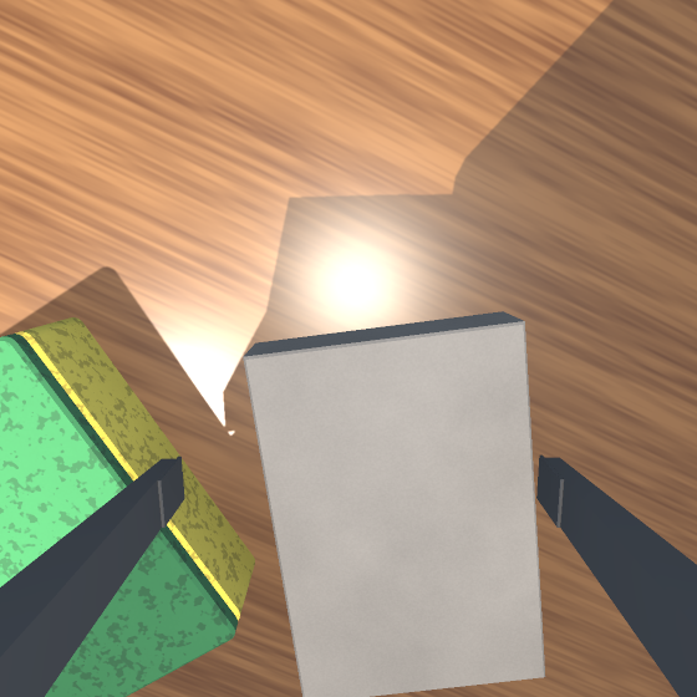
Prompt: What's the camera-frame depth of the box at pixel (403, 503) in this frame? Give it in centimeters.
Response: It's roughly 15.7 cm from the lens.

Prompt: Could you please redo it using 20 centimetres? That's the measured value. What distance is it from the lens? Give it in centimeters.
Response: 20 cm.

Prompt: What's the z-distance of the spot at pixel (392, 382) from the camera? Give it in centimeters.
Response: The depth is 19 cm.

